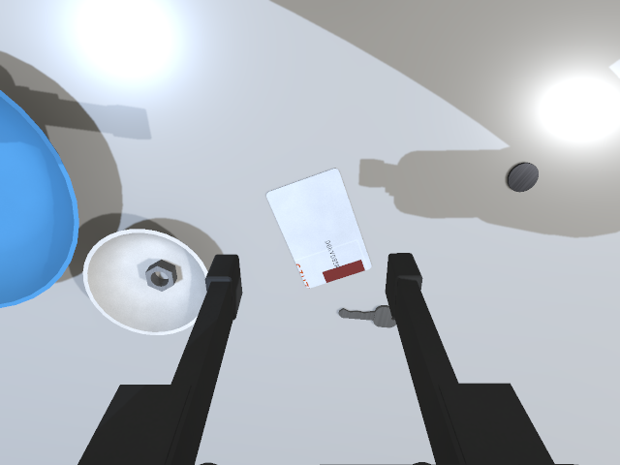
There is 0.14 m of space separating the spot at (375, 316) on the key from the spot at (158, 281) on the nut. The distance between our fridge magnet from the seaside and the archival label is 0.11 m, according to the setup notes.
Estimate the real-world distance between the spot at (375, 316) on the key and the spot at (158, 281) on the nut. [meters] 0.14m
